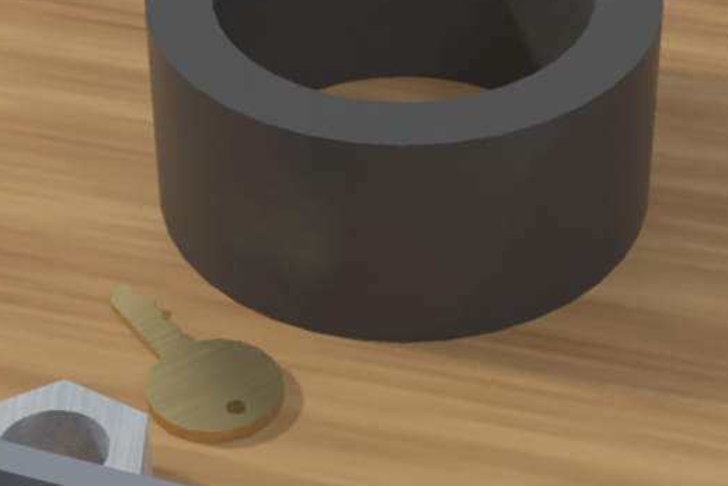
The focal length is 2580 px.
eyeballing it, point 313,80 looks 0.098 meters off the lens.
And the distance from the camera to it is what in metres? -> 0.567 meters.
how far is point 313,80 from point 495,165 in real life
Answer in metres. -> 0.097 meters.
